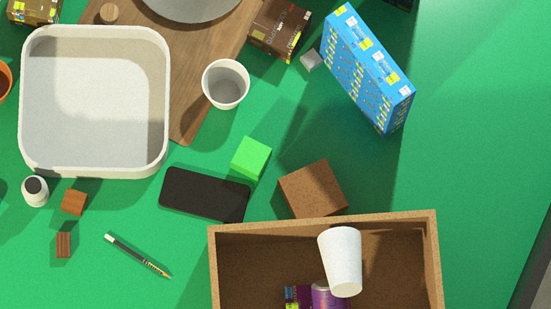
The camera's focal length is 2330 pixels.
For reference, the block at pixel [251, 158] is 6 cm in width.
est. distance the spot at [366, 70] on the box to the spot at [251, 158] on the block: 32 cm.
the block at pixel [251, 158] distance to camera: 434 cm.
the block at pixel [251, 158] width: 6 cm.
